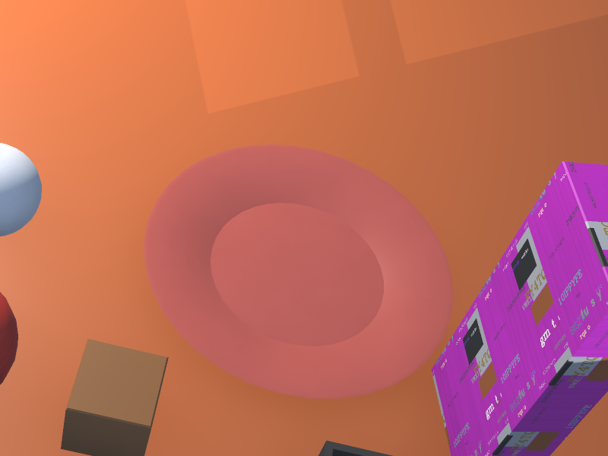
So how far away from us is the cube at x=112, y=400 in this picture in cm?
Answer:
52 cm
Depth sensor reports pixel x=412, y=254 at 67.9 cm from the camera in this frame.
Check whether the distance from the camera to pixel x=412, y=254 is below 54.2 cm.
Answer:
no
